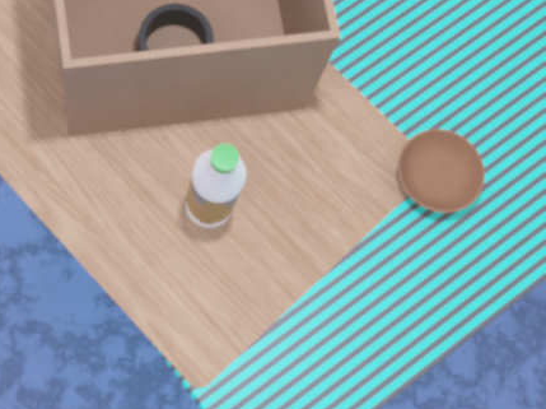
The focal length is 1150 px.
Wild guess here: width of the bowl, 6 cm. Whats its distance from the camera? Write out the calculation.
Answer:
Physical size ≈ 10.3 cm
Edges: (399, 170), (484, 170)
Size in pixels = 484 − 399 = 85 px
Distance from the camera = focal length × physical size ÷ size in pixels = 1150 × 10.3 ÷ 85 = 139.4 cm
